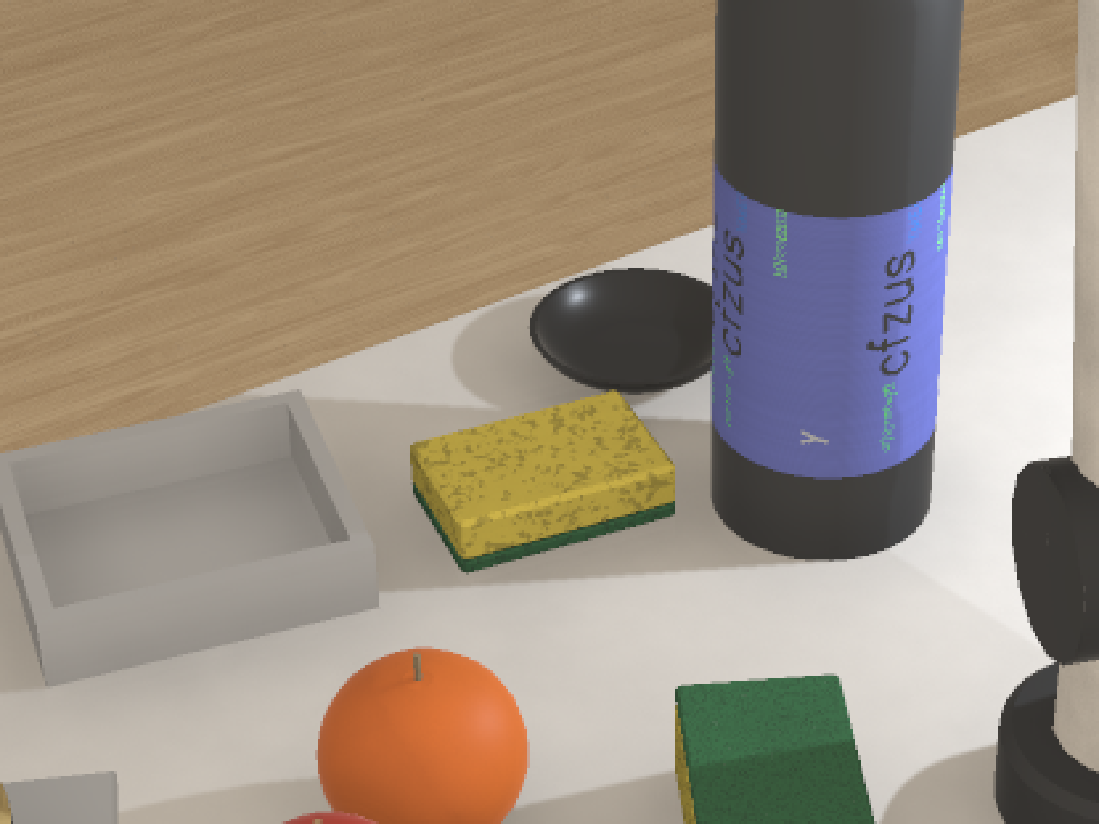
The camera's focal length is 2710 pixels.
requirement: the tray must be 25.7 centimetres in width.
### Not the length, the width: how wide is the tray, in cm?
12.7 centimetres.

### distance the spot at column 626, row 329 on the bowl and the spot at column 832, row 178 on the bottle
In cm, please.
24 centimetres.

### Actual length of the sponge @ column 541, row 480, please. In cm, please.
9.4 centimetres.

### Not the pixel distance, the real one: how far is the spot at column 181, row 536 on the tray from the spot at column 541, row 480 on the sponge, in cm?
14.2 centimetres.

